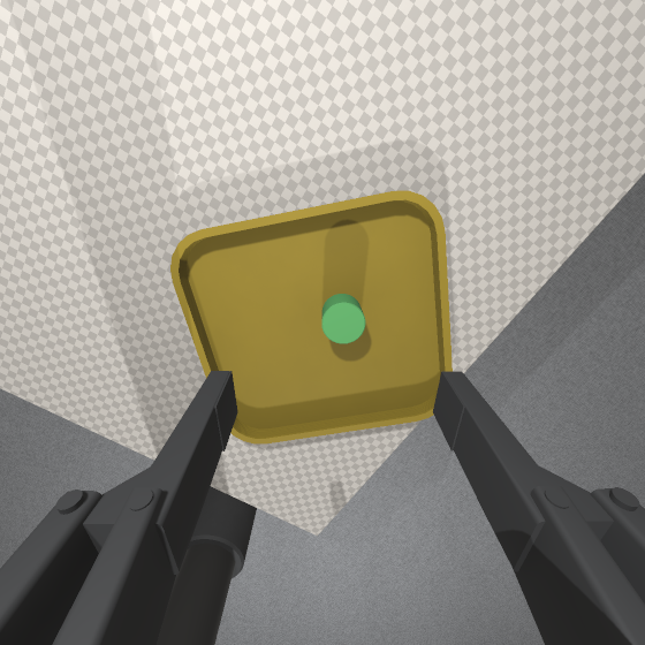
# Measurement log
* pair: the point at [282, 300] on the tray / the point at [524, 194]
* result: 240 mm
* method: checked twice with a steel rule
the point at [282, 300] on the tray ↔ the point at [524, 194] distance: 240 mm
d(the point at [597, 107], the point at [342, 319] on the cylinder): 271 mm
